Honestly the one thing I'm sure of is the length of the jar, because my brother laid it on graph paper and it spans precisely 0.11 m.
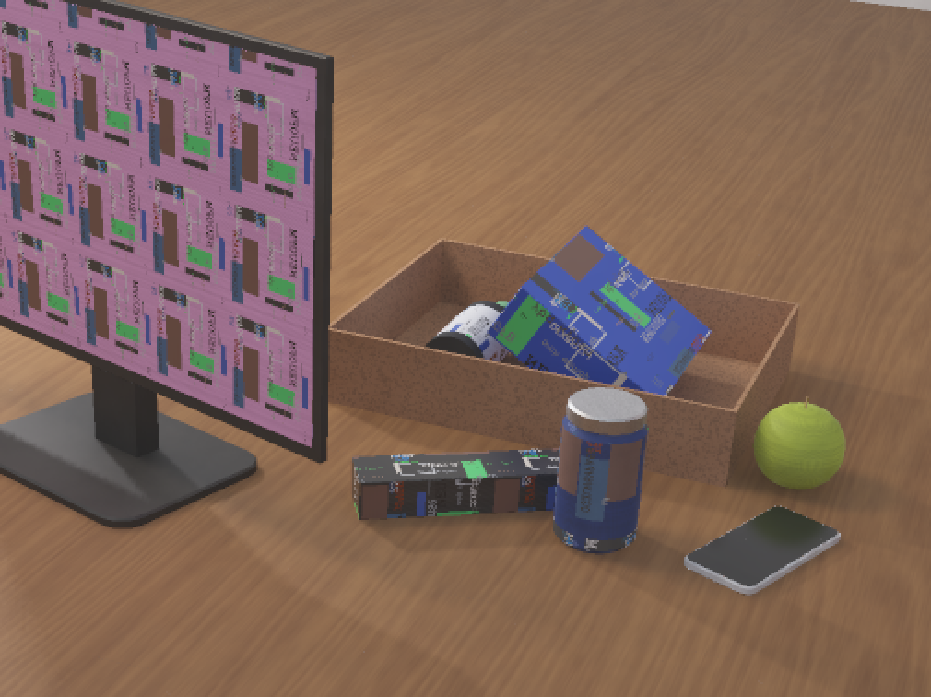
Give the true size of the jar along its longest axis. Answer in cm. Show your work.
Actual size = 11.0 cm (from the question)
There's nothing to calculate: the length is 11.0 cm.
